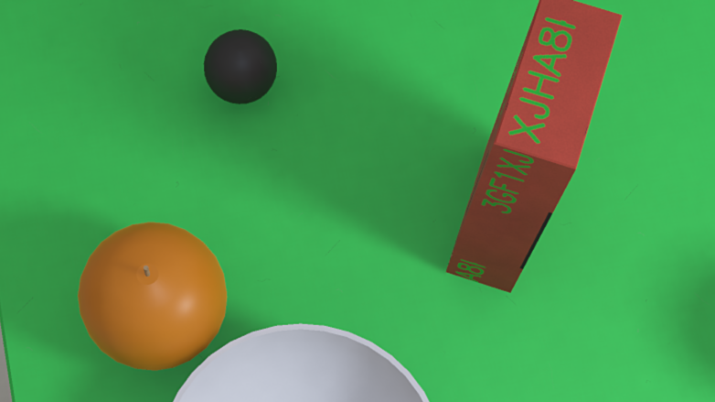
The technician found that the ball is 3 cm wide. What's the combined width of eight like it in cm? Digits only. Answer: 24
